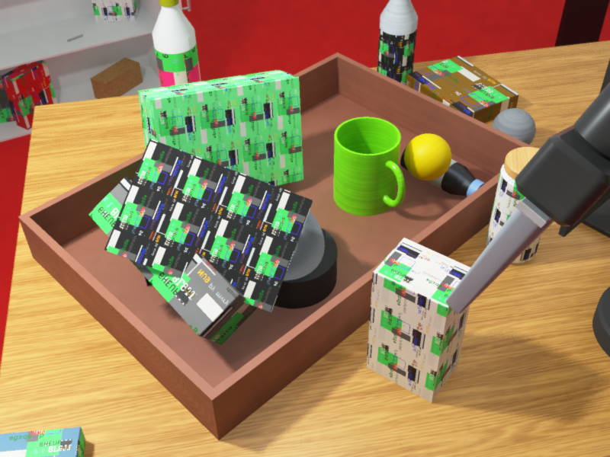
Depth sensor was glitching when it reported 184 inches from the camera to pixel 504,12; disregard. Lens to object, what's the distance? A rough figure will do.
~135 inches
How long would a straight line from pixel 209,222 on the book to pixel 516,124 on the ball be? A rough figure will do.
~21 inches
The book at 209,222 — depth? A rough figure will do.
~34 inches
